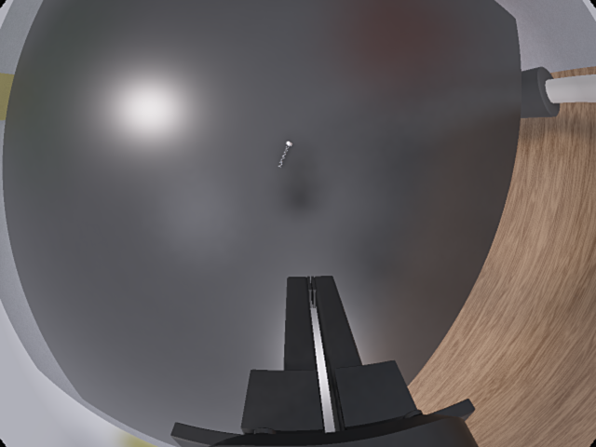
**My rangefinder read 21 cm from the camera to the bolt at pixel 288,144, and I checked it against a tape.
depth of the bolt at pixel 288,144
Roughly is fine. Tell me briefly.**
The bolt at pixel 288,144 is at a depth of 21 cm.

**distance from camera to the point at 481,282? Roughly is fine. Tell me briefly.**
The camera sees the point at 481,282 at a depth of 42 cm.

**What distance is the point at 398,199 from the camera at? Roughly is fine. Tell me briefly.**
The point at 398,199 sits 23 cm from the camera.

